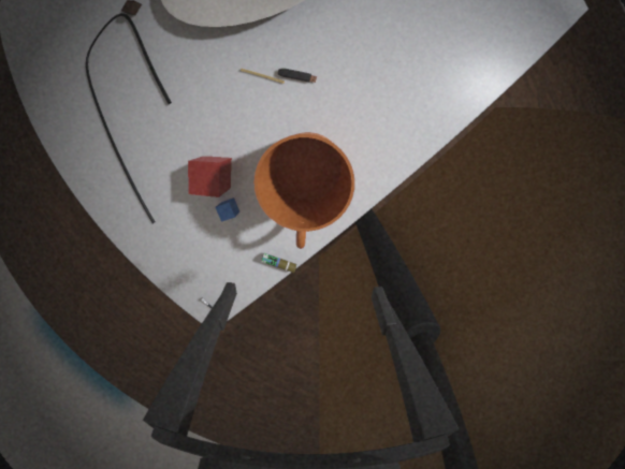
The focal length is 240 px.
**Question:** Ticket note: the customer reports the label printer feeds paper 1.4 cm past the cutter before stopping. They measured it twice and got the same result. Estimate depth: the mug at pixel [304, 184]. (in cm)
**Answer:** 29.4 cm

